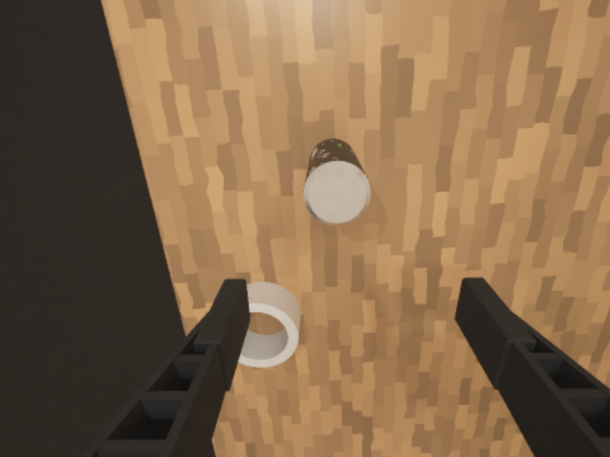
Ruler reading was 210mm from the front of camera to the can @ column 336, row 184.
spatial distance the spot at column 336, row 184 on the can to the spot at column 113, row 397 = 1421mm
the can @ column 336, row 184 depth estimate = 210mm
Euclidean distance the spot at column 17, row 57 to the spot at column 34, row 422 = 1294mm
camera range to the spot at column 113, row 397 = 1253mm
